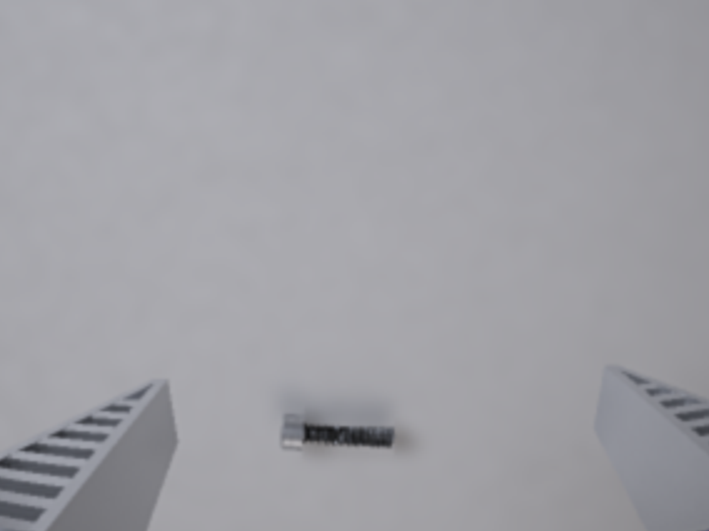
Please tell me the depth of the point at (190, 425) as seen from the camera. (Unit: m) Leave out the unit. 0.297
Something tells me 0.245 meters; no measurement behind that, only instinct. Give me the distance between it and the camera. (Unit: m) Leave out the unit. 0.297
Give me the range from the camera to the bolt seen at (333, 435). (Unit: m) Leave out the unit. 0.289
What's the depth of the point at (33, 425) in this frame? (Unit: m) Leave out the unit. 0.293
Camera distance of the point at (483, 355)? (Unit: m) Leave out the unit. 0.296
